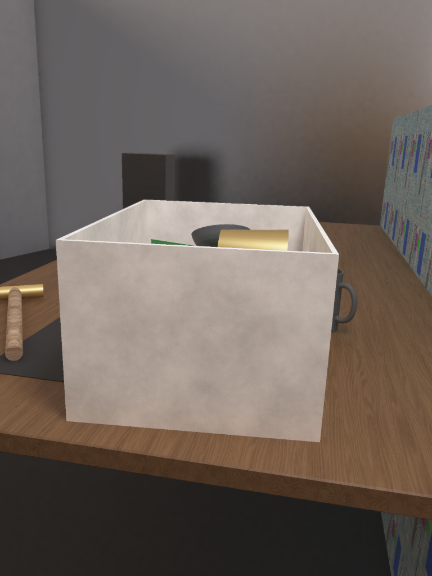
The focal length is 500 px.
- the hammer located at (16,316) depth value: 86.8 centimeters
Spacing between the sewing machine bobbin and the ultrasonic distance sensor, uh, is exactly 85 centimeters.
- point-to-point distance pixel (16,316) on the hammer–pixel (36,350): 10.9 centimeters
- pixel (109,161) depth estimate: 444.7 centimeters
